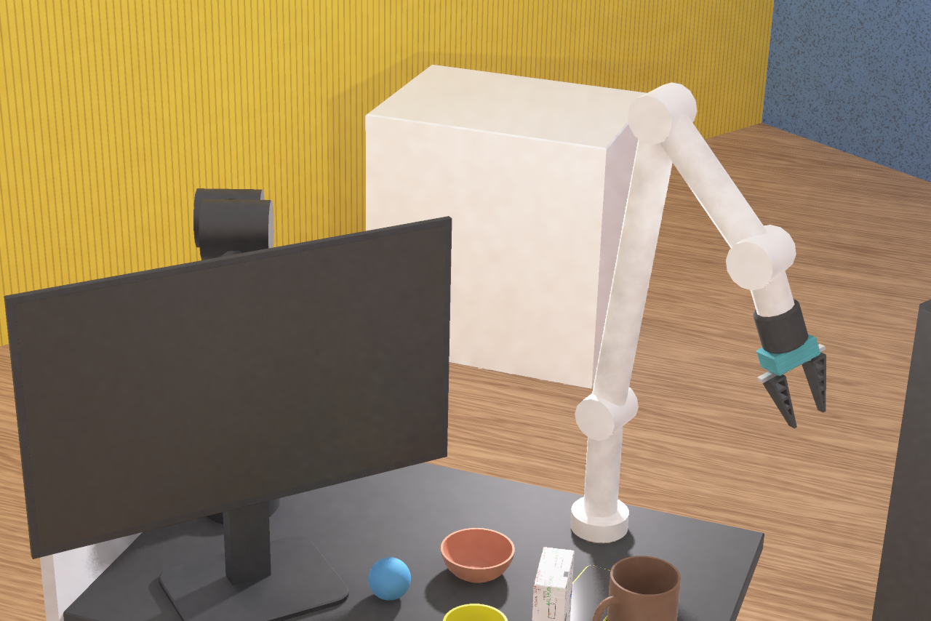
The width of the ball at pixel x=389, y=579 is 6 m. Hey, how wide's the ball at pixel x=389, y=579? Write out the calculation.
6 m can't be right, so I'll go by the picture.
Depth ≈ 223.6 cm
Edges: (368, 578), (410, 578)
Span in the image = 410 - 368 = 42 px
Focal length ≈ 1700 px
Actual span = depth * span in the image / focal length = 223.6 * 42 / 1700 = 5.5 cm
